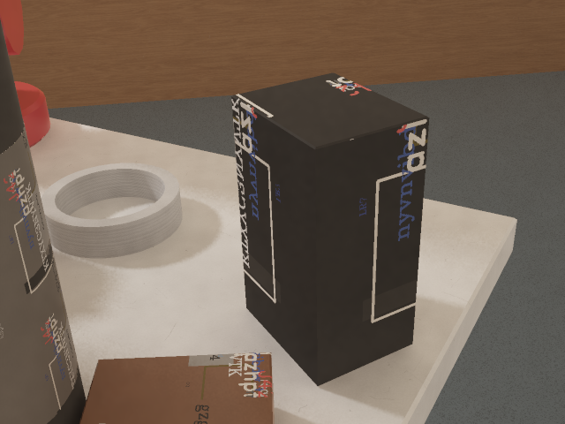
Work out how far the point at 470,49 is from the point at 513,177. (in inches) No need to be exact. 42 in.
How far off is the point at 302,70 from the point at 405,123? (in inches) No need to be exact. 120 in.
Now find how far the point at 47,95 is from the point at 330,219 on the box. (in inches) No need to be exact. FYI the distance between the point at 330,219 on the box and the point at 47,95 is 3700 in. 3700 in can't be right. It looks like about 123 in.
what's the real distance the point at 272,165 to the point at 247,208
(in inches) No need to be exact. 2 in.
